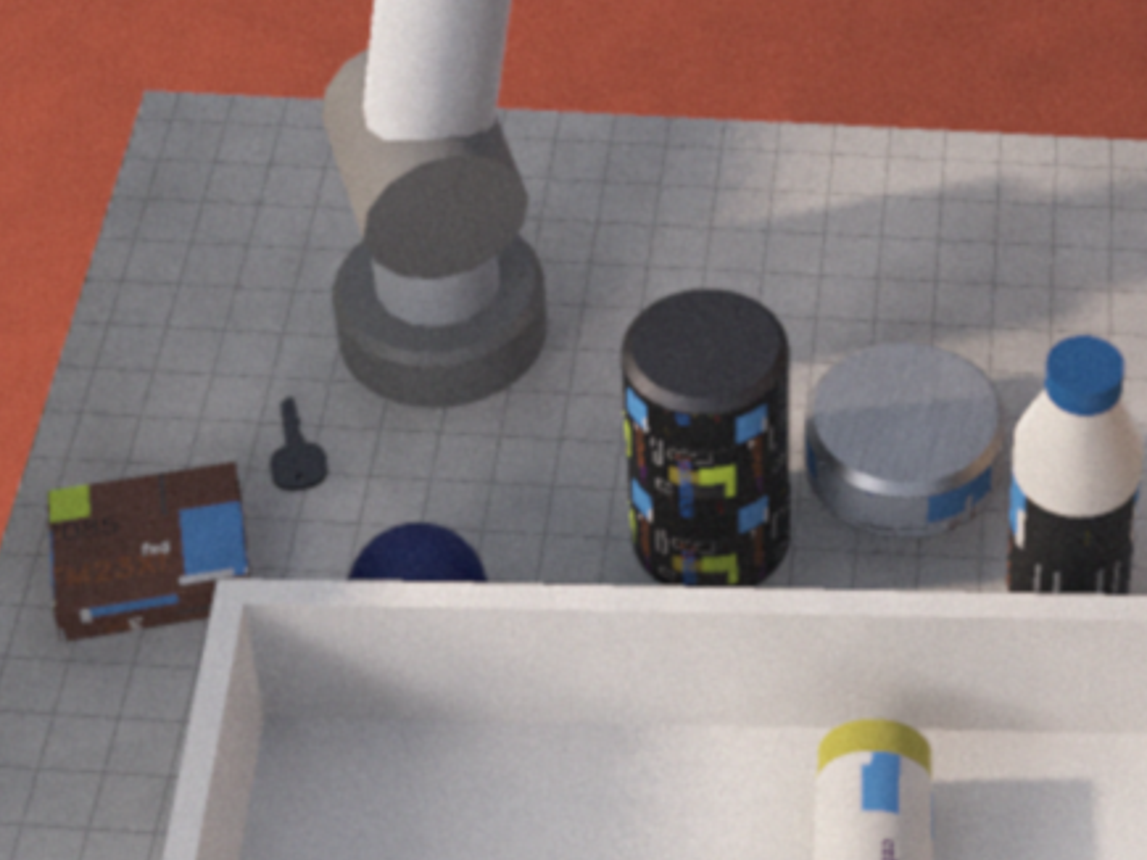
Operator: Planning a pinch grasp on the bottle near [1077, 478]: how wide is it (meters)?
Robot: The bottle near [1077, 478]: about 0.05 m.
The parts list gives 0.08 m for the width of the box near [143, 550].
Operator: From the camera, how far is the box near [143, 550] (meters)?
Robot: The depth is 1.41 m.
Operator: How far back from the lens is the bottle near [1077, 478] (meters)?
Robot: 1.33 m from the camera.
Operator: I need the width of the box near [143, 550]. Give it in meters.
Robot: 0.08 m, going by the figure you gave.
